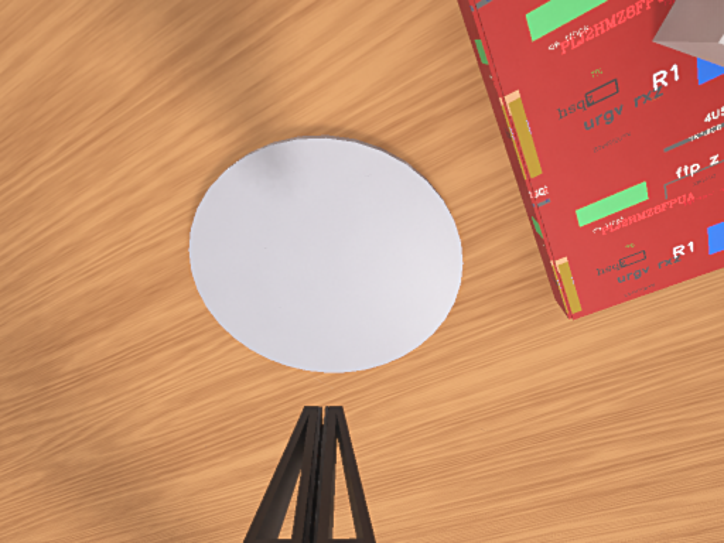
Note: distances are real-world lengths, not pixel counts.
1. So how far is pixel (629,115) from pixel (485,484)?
19.6 centimetres.
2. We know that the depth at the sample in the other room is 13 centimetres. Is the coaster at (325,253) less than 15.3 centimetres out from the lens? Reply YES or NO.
YES.
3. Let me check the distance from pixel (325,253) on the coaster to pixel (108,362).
11.4 centimetres.
